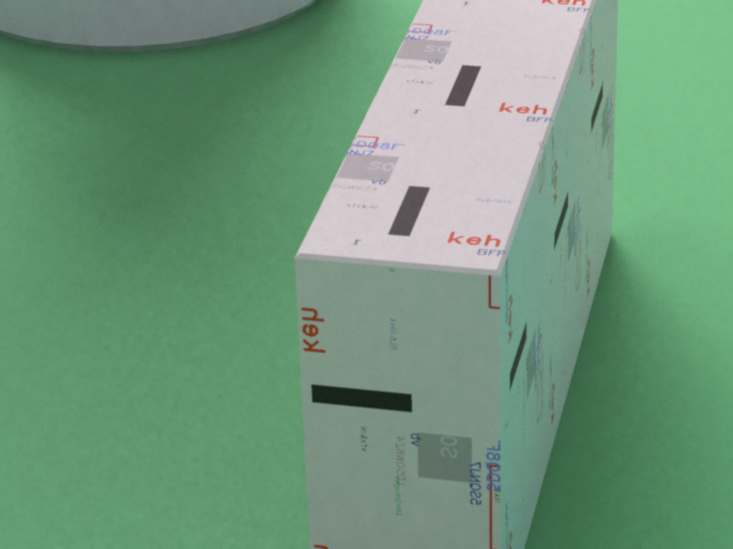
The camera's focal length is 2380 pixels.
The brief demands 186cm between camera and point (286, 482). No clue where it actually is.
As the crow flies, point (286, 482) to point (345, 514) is 6cm.
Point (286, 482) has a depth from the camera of 54cm.
